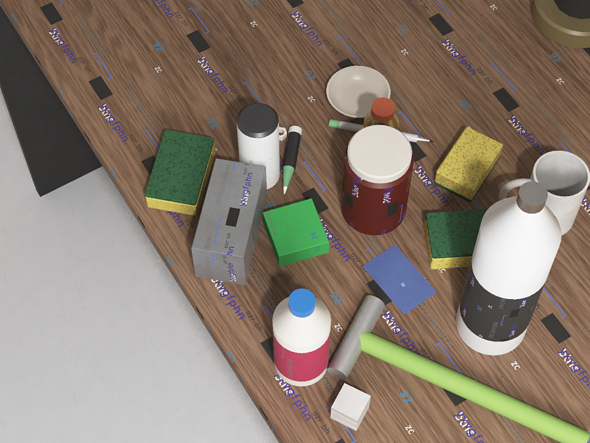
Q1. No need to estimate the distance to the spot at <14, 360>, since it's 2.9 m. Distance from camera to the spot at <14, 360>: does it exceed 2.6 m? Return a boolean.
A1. true

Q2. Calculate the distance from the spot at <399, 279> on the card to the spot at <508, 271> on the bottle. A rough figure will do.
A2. 0.3 m

